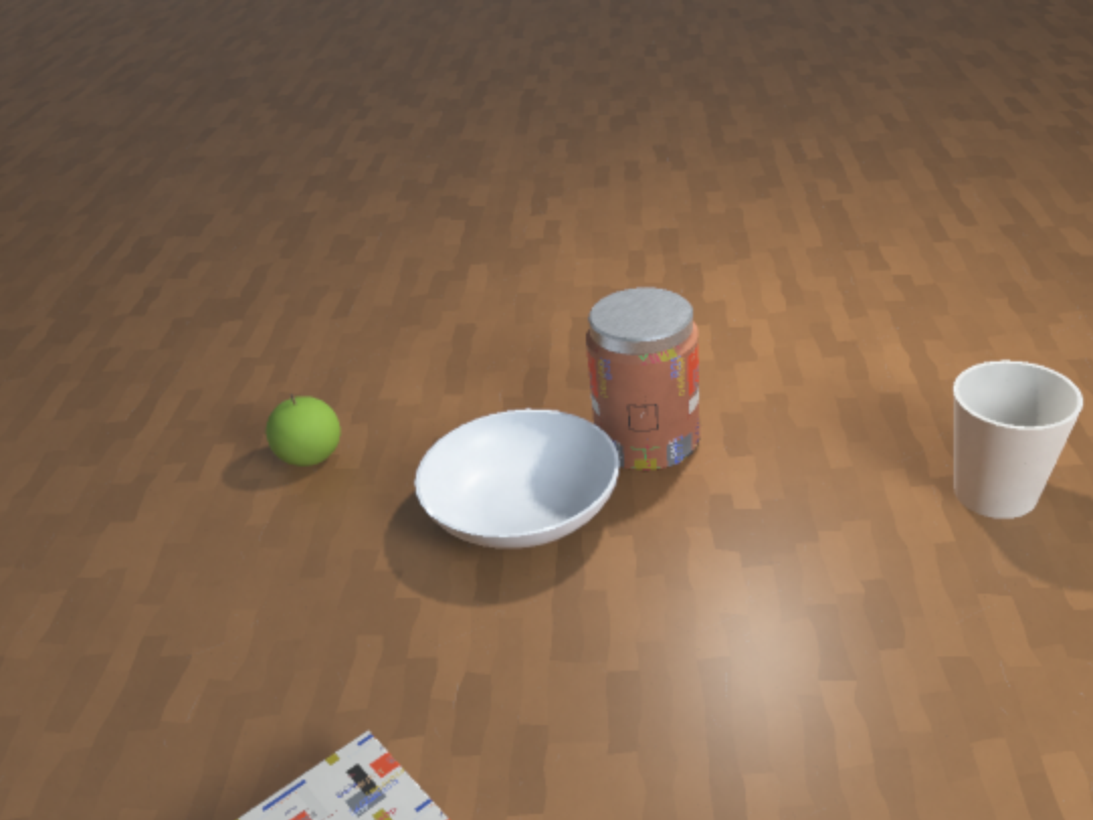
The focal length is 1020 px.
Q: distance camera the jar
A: about 777 millimeters
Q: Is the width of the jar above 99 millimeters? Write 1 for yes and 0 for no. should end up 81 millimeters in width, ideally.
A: 0
